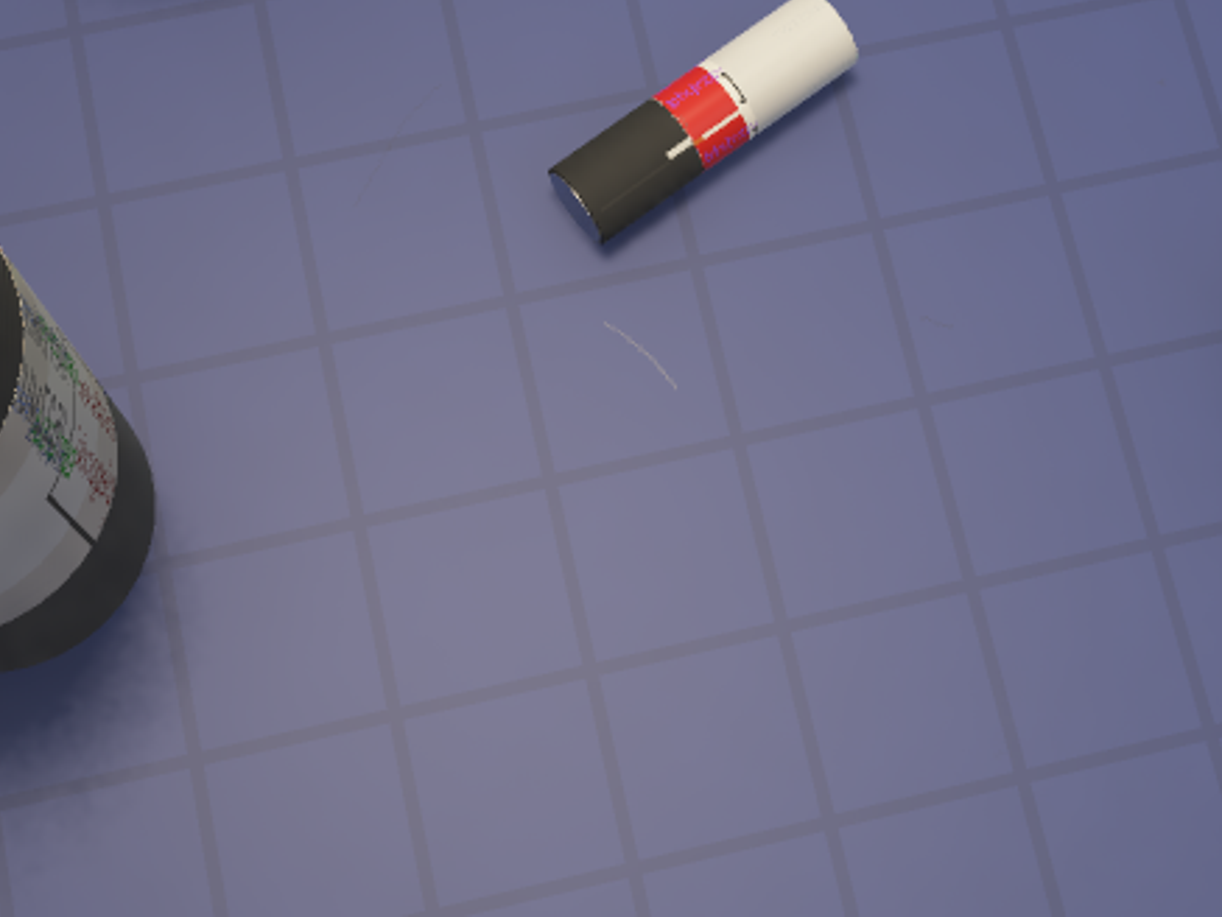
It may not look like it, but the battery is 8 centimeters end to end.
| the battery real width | 2.1 centimeters |
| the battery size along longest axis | 8 centimeters |
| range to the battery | 57.2 centimeters |
